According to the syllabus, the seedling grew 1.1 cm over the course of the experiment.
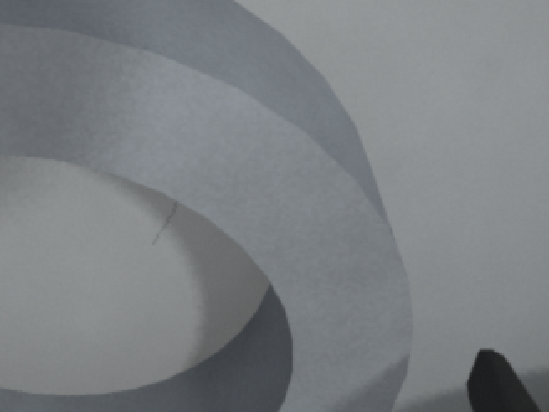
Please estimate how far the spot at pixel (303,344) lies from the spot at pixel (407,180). Approx. 3.2 cm.
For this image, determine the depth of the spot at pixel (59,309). Approx. 13.4 cm.
